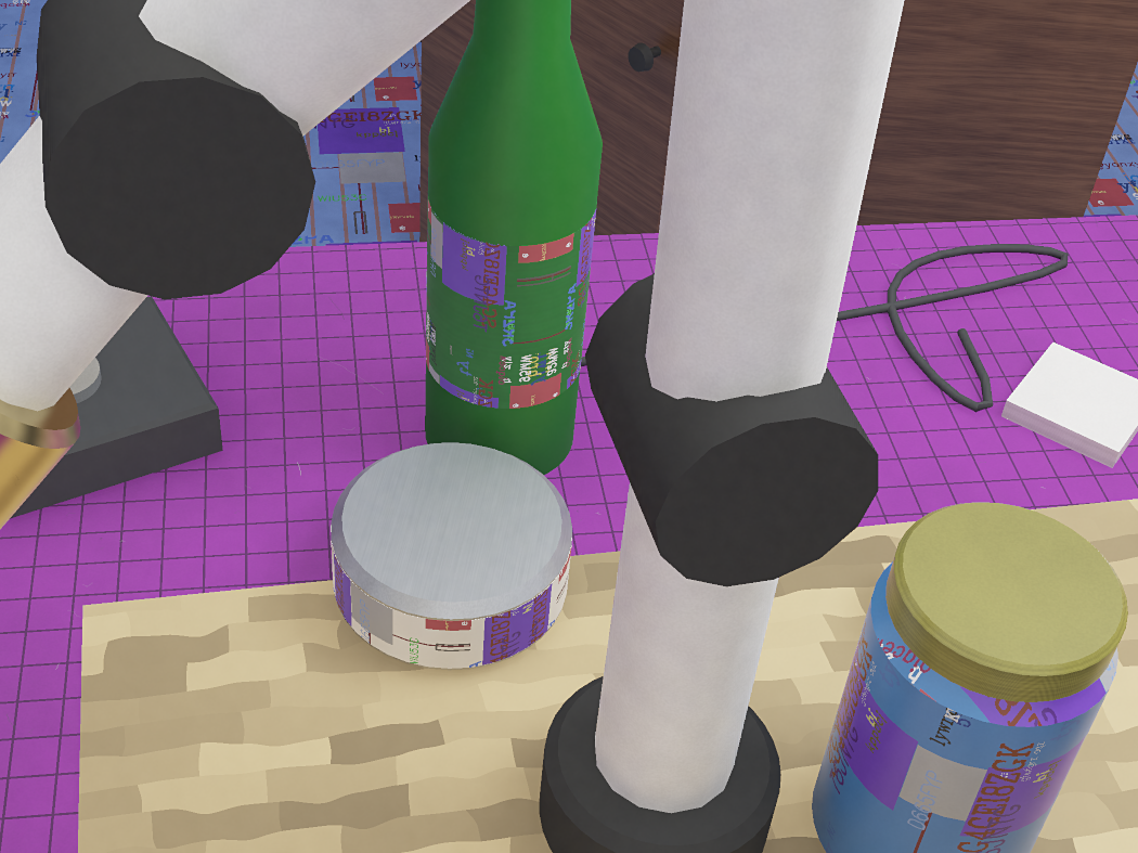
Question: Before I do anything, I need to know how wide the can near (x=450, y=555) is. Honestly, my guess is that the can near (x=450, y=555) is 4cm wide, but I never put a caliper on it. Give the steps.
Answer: Depth ≈ 55.3 cm
Opposite edges: (332, 556), (569, 556)
Span in the image = 569 − 332 = 237 px
Focal length ≈ 1610 px
Actual span = depth × span in the image / focal length = 55.3 × 237 / 1610 = 8.1 cm
